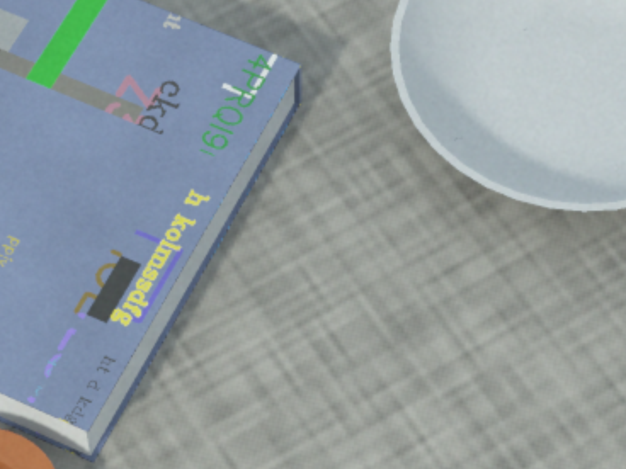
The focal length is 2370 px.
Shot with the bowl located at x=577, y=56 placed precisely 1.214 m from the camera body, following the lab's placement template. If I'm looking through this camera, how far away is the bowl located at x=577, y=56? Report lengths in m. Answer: 1.214 m
